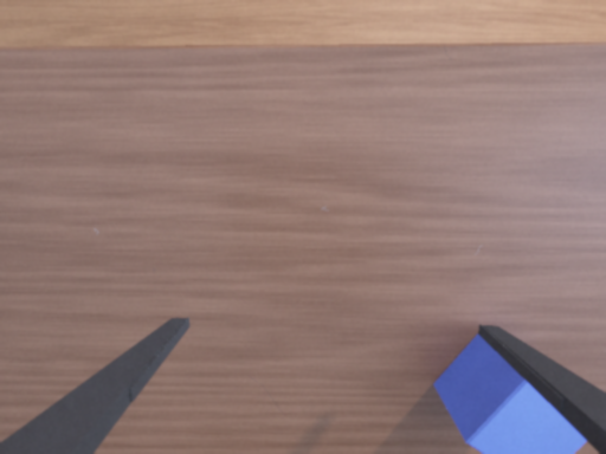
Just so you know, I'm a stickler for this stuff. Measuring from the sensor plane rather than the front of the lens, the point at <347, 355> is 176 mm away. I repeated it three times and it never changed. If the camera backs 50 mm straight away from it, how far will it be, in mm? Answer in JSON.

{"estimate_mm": 226}

